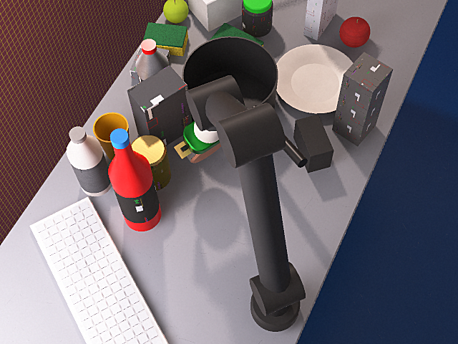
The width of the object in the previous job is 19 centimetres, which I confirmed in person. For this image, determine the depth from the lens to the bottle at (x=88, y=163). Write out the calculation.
Actual size ≈ 6.4 cm
Opposite edges: (72, 167), (103, 155)
Size in the image = √((103 − 72)² + (167 − 155)²) = 33 px
Focal length ≈ 680 px
Distance = focal length × actual size / size in the image = 680 × 6.4 / 33 = 131.9 cm
